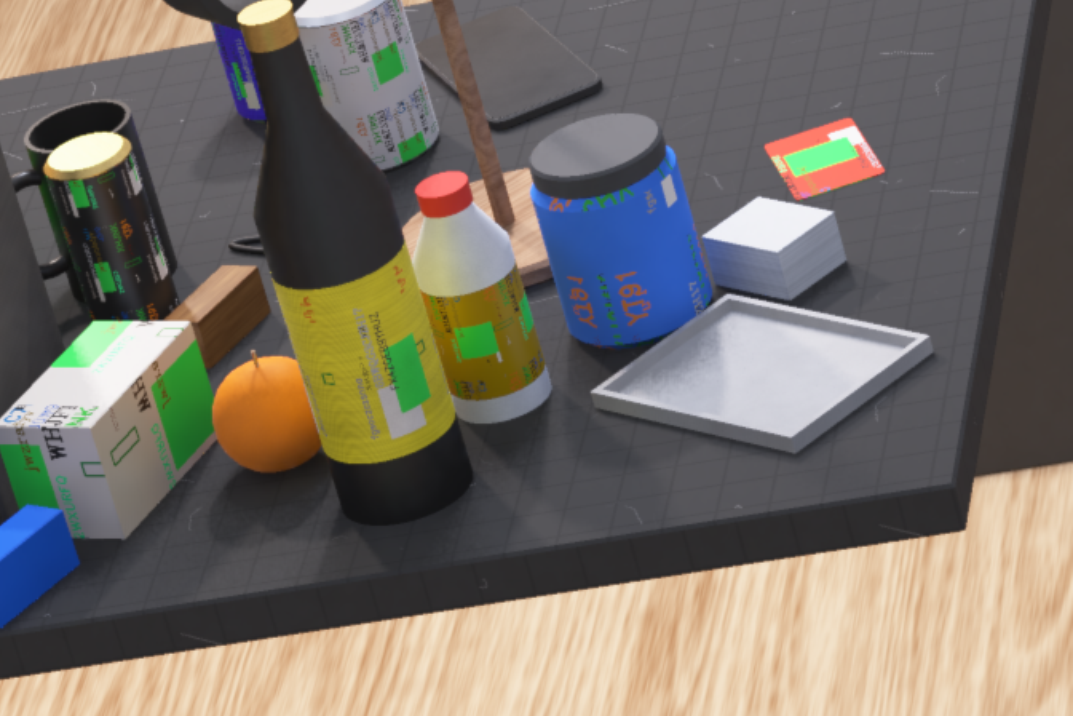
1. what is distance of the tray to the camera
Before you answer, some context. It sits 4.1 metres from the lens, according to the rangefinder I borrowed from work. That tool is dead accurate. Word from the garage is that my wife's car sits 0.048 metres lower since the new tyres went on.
4.1 metres.
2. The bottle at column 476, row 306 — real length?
0.15 metres.
